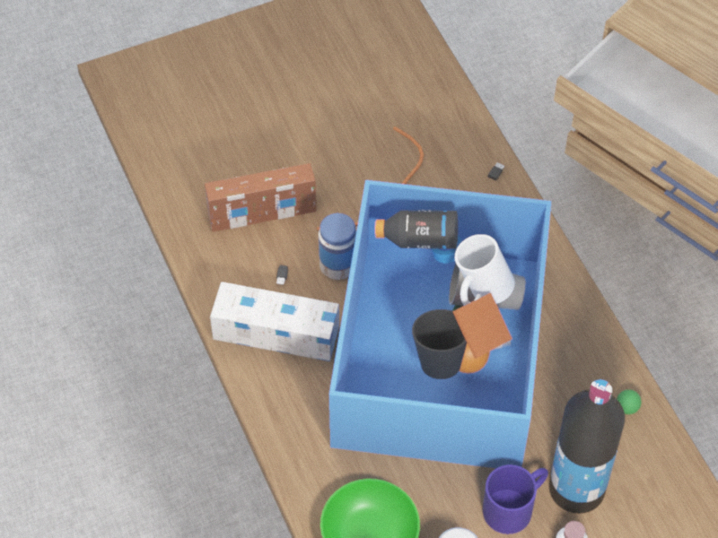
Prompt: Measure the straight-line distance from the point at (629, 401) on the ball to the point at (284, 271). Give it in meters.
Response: Roughly 0.61m.

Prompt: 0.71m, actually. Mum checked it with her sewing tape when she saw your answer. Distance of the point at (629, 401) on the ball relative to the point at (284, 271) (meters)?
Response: 0.71m.

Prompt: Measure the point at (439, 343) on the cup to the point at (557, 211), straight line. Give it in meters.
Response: Roughly 1.3m.

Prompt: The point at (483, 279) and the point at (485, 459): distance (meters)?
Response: Roughly 0.33m.

